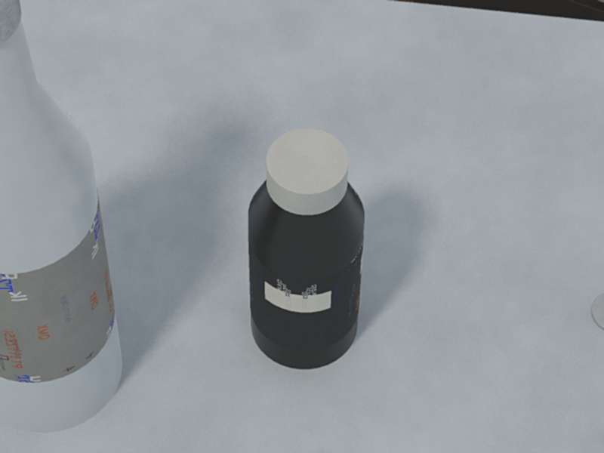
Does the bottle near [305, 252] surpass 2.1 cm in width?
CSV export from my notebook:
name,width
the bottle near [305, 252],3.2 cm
Yep
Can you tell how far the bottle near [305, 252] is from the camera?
47.5 cm
